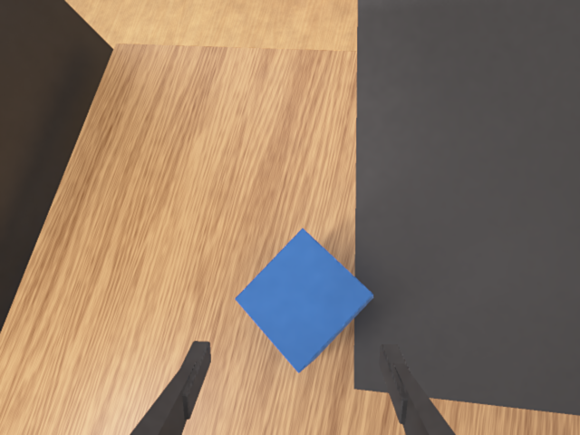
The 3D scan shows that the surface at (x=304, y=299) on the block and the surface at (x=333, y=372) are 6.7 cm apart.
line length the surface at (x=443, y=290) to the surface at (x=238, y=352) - 13.8 cm
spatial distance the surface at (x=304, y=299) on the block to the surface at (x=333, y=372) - 6.7 cm
